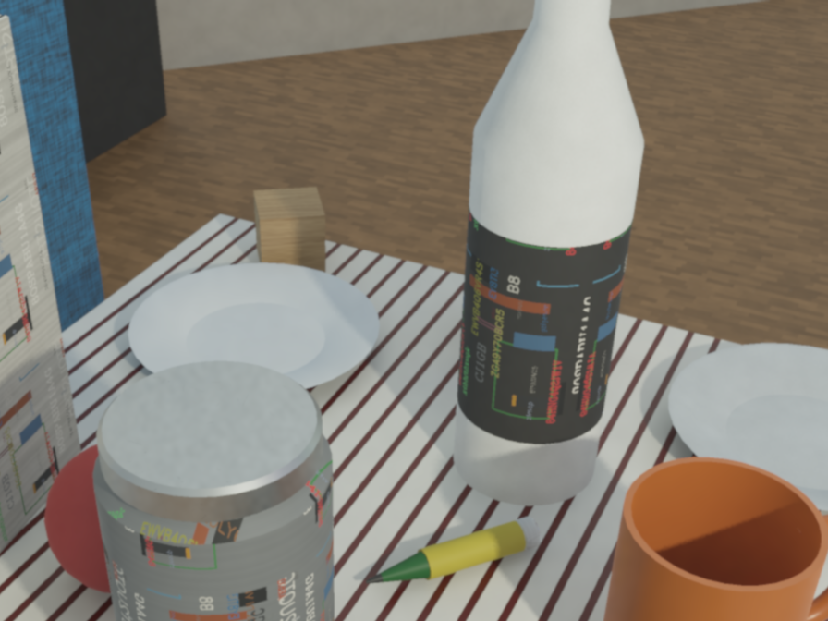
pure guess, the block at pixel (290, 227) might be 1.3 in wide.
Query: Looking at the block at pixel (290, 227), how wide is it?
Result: Probably around 1.8 in.
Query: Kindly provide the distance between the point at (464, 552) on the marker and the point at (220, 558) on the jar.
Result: ~7.2 in
